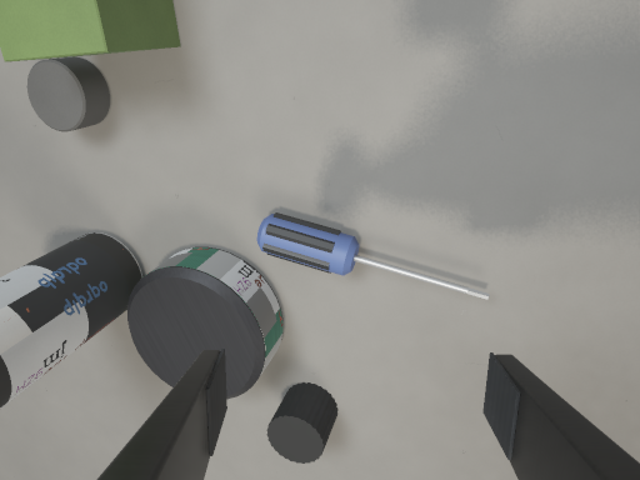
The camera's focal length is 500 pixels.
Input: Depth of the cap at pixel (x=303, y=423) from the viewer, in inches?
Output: 10.9 inches.
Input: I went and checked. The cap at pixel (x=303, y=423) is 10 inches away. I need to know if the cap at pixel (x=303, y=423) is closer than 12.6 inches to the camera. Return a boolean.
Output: True
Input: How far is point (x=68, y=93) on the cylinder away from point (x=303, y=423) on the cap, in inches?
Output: 7.7 inches.
